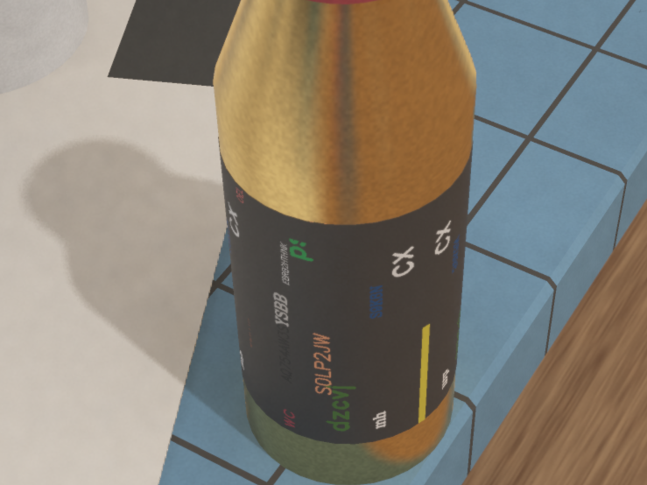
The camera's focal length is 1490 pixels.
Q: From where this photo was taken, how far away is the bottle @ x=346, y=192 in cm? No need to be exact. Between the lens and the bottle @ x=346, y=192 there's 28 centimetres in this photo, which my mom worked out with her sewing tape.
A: Depth: 28 centimetres.
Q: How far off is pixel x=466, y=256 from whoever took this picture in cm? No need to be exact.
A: 40 centimetres.
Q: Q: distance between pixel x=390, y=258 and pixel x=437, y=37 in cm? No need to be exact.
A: Straight line: 5 centimetres.
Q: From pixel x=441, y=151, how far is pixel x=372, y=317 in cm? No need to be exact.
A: Straight line: 4 centimetres.
